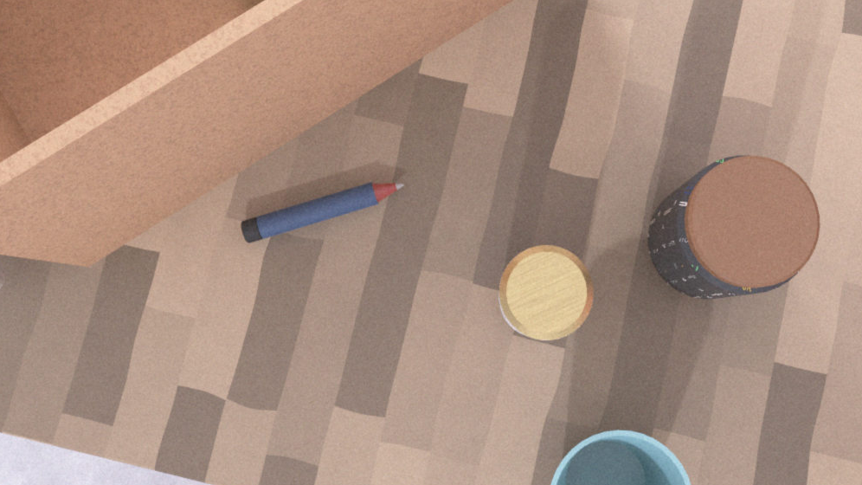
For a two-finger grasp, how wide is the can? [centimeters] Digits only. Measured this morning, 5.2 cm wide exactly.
5.2

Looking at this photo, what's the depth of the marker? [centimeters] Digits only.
70.7

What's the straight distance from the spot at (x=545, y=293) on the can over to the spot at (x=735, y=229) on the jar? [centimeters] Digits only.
11

